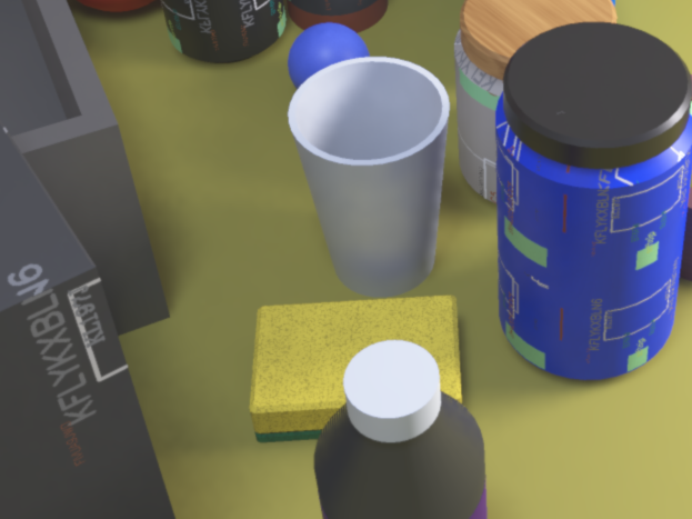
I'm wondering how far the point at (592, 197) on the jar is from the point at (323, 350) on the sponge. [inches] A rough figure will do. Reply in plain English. It's about 6 inches.
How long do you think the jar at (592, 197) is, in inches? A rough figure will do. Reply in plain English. That's around 6 inches.
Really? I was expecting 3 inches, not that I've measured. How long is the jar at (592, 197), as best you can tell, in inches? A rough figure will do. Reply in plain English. Around 6 inches long.
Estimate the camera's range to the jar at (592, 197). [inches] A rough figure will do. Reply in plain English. Depth: 21 inches.
